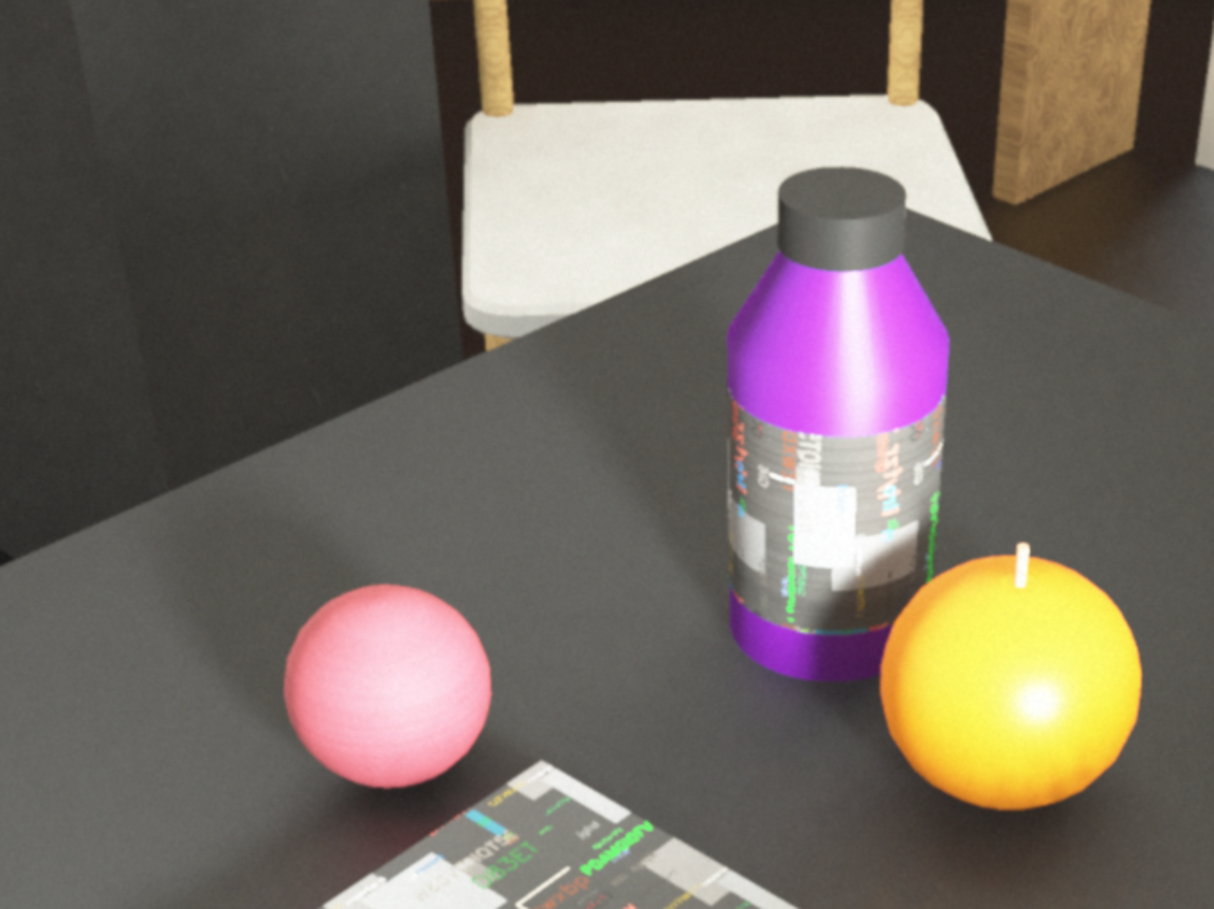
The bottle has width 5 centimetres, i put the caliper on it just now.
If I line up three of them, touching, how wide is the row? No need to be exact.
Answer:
15 centimetres
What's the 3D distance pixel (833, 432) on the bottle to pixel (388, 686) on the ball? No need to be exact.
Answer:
about 11 centimetres
